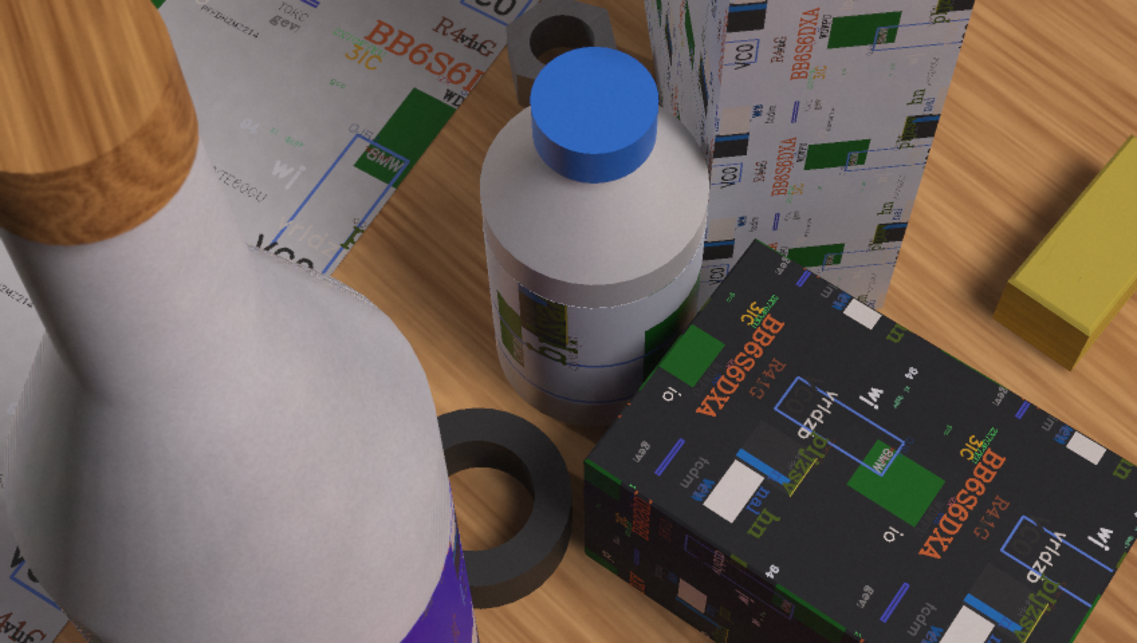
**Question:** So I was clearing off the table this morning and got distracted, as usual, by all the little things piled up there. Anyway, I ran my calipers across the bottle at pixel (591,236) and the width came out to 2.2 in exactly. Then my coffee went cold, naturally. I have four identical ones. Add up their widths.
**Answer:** 8.8 in

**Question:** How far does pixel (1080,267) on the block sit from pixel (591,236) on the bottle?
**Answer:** approx. 6.3 in

